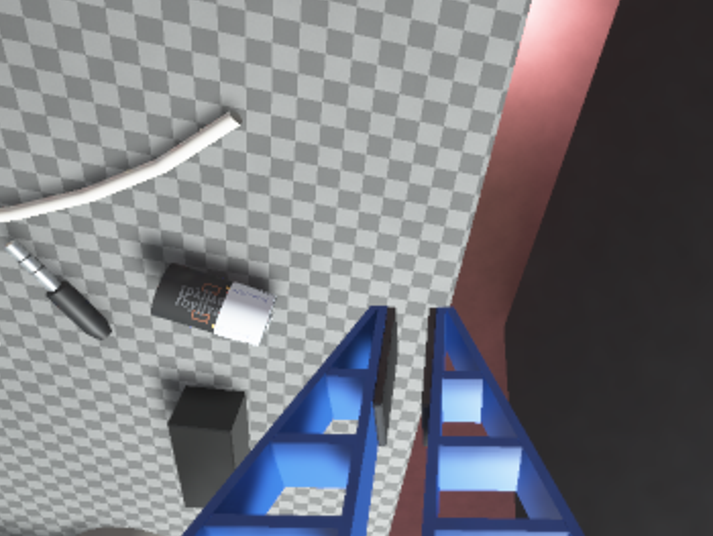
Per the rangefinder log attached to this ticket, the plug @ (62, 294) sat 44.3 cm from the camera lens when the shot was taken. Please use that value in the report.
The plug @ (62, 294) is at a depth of 44.3 cm.
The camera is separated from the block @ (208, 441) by 48.9 cm.
